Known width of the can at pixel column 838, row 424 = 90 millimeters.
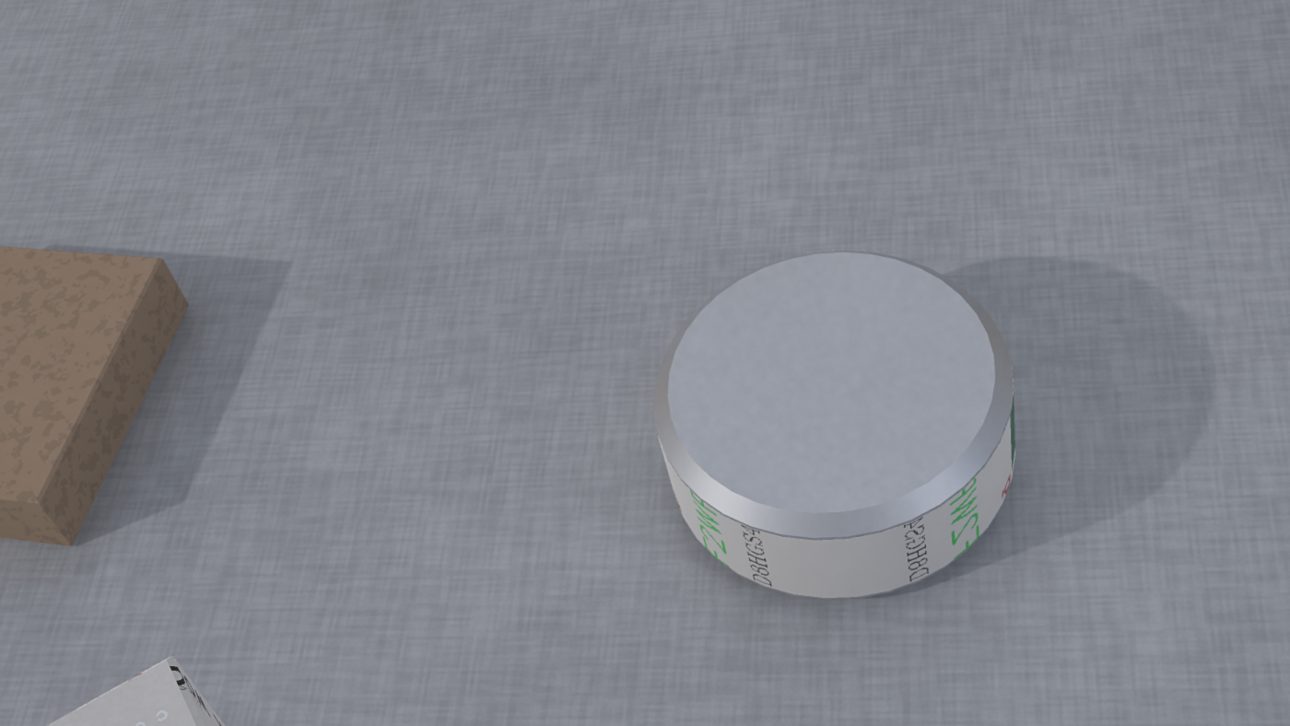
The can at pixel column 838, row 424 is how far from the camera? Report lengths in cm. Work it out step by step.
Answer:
Real size: about 9.0 cm (from the question)
Edges: (658, 435), (1013, 415)
Size in the image = sqrt((1013 - 658)^2 + (435 - 415)^2) = 356 px
Focal length: about 1850 px
Distance = focal length * real size / size in the image = 1850 * 9.0 / 356 = 46.8 cm
